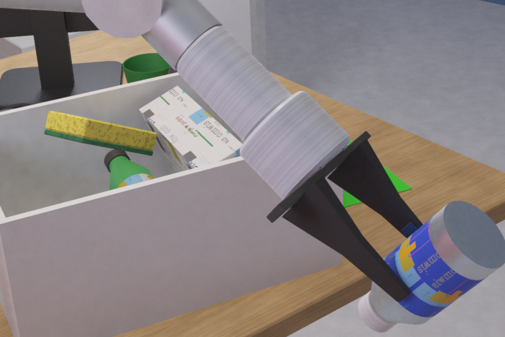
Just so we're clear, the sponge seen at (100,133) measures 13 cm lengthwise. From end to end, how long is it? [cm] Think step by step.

Actual span ≈ 13.0 cm (given)
There's nothing to calculate: the length is 13.0 cm.
